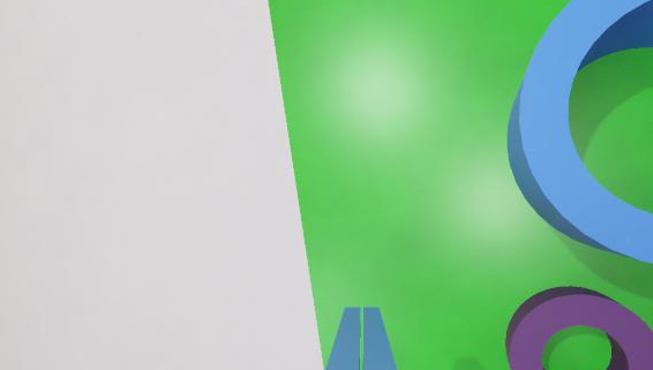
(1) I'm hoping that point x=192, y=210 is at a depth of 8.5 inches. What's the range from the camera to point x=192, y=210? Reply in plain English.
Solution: Maybe 9.6 inches.
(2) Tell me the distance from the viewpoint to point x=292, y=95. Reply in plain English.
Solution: 8.8 inches, roughly.
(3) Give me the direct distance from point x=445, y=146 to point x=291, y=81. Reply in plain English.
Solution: Straight line: 3.8 inches.
